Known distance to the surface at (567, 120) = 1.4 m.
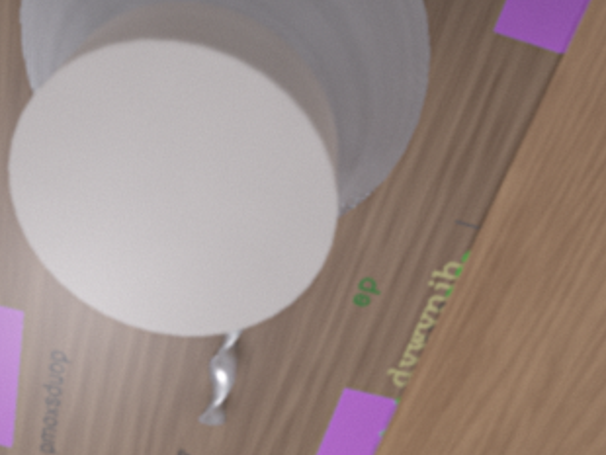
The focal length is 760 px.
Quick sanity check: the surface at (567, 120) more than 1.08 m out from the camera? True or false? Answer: True.
